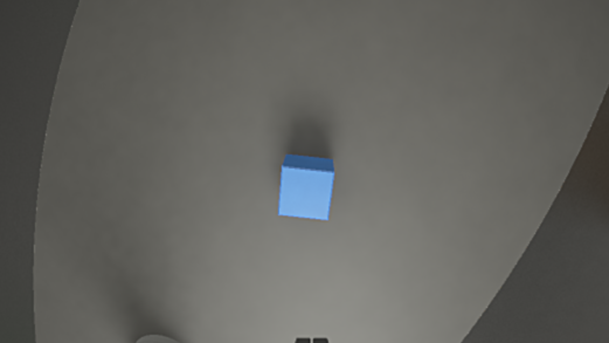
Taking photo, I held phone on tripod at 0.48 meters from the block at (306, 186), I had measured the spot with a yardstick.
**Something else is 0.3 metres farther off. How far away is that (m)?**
0.78

